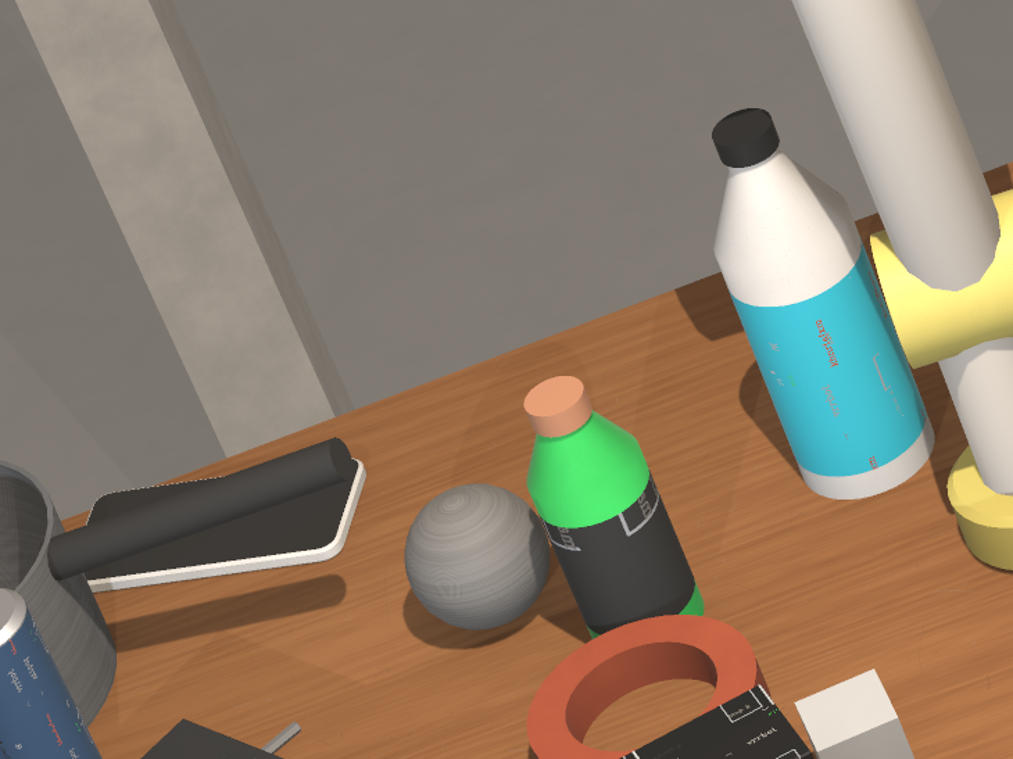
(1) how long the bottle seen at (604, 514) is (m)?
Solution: ~0.13 m
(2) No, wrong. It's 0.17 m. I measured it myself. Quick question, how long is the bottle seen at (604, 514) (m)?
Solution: 0.17 m
